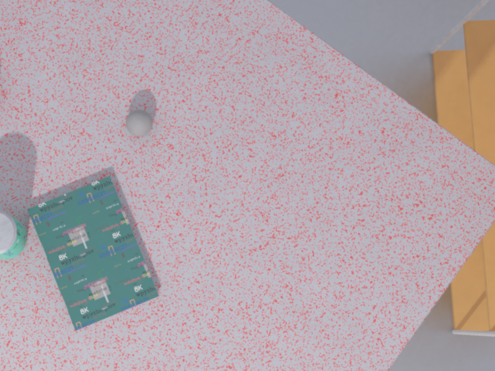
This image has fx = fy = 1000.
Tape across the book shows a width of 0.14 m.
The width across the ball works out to 0.04 m.
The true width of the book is 0.14 m.
